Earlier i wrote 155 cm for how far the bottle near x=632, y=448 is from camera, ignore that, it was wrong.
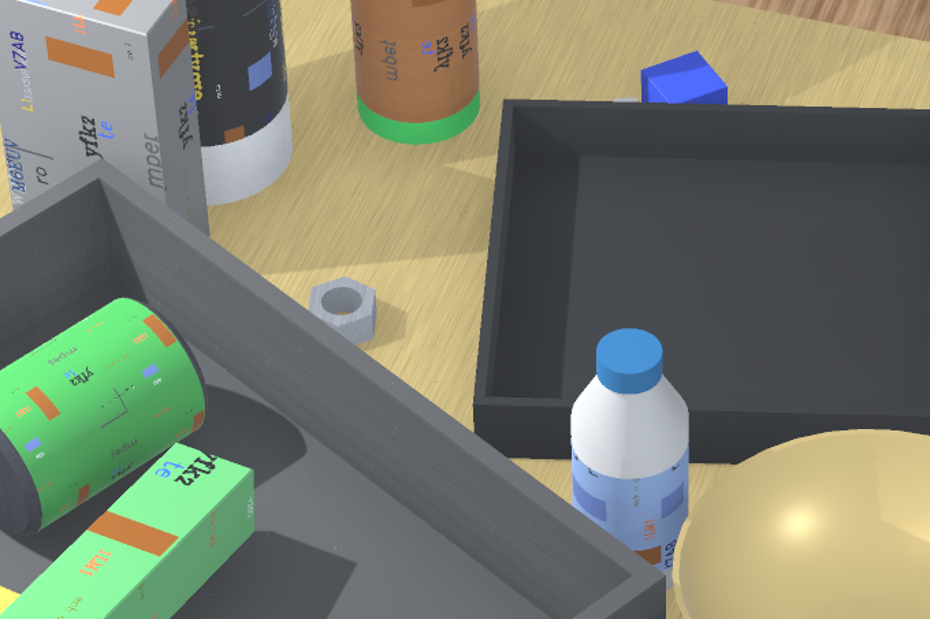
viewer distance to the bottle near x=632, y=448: 192 cm
